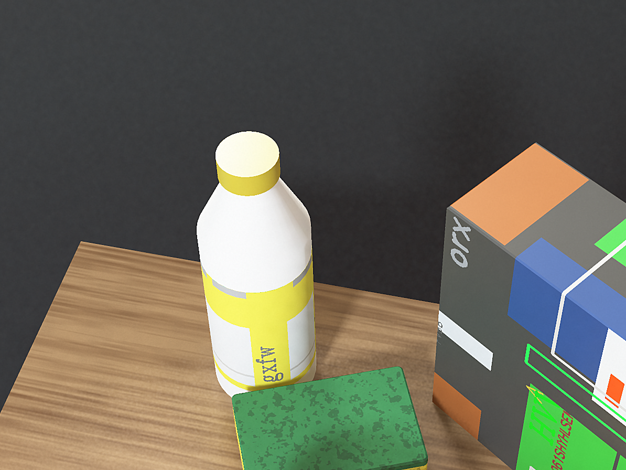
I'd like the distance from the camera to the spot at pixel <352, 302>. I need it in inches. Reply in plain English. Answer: Relative to the camera, the spot at pixel <352, 302> sits at a depth of 30.9 in.
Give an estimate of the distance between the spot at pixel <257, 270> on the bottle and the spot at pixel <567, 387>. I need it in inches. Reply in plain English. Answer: As the crow flies, the spot at pixel <257, 270> on the bottle to the spot at pixel <567, 387> is 6.2 in.
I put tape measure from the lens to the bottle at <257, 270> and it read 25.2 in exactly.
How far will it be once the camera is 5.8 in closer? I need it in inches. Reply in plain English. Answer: That comes to 19.4 in.
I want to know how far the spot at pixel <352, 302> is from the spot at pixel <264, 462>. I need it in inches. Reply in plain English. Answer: Going straight from the spot at pixel <352, 302> to the spot at pixel <264, 462> covers 5.4 in.
